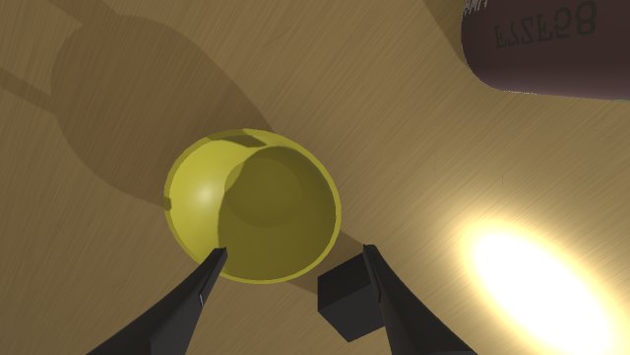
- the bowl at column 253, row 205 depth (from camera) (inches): 7
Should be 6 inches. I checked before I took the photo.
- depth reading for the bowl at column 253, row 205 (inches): 6
